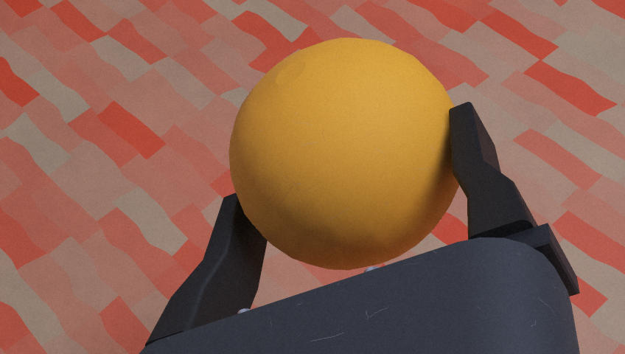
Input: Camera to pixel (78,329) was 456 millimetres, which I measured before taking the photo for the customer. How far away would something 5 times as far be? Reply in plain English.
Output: That would be 2280 millimetres.
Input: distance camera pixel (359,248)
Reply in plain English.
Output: It's 233 millimetres away.
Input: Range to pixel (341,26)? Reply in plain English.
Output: 581 millimetres.
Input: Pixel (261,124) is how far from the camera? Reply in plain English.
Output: The camera is 232 millimetres from pixel (261,124).
